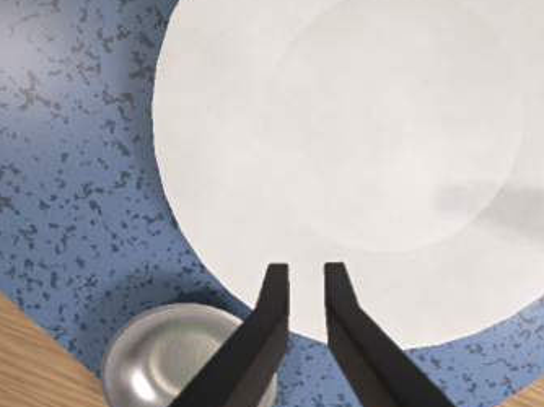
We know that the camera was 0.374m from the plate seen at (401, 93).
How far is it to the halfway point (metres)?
0.187
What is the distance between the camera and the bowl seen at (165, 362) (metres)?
0.442
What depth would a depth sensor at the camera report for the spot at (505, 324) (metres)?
0.428
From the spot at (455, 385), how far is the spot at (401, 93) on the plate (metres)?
0.254
